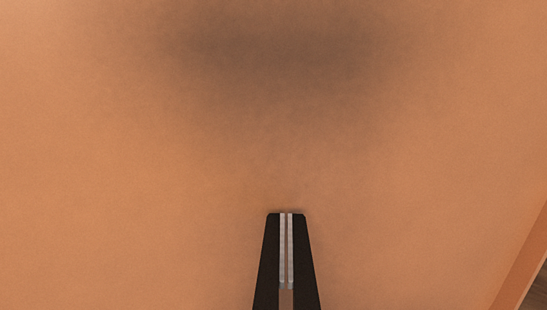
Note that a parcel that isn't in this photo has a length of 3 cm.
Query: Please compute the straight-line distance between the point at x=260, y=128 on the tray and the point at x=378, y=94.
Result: Roughly 4.2 cm
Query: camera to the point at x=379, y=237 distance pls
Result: Roughly 16 cm
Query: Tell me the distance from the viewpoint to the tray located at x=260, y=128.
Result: Roughly 12.4 cm
